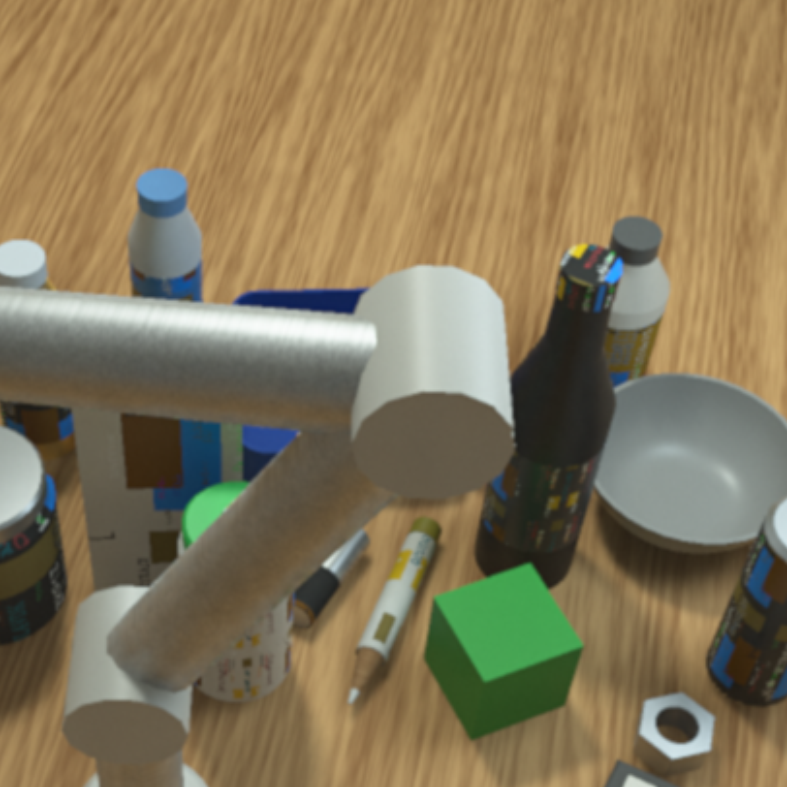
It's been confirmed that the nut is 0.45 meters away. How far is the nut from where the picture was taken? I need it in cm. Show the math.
Distance ~ 45.0 cm (your figure)
No estimate is needed, so the answer is 45.0 cm.
